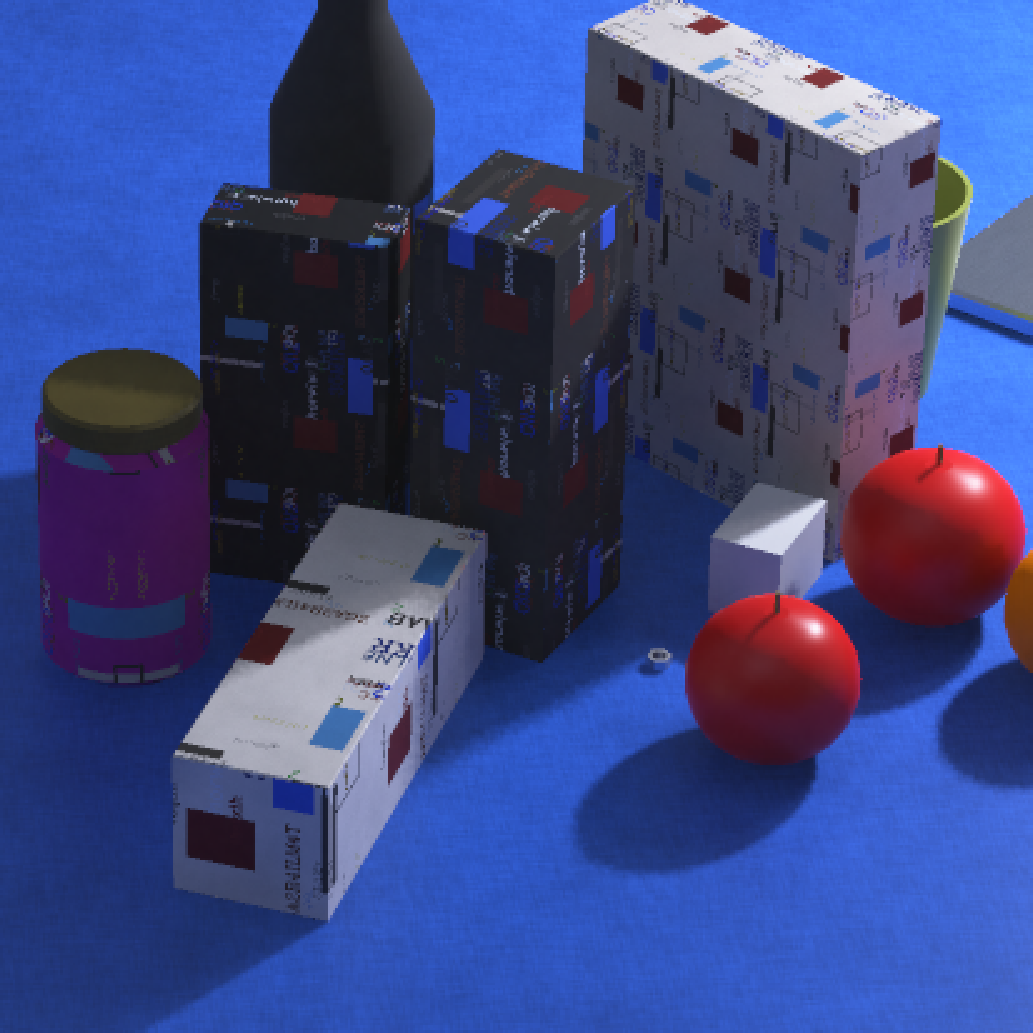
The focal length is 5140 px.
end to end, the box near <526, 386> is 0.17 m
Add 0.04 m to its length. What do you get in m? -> 0.21 m
